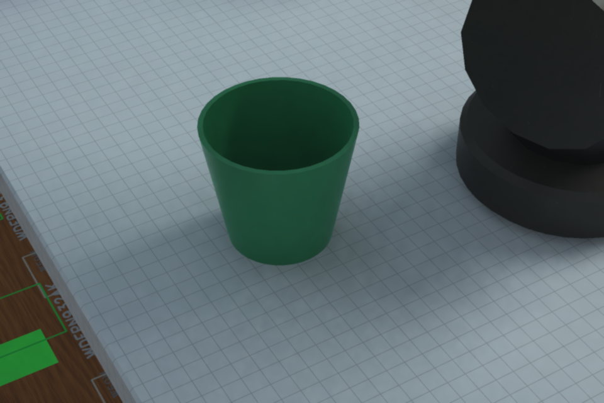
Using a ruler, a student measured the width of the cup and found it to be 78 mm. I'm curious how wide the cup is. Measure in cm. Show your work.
True size = 7.8 cm (from the question)
So the width is 7.8 cm.
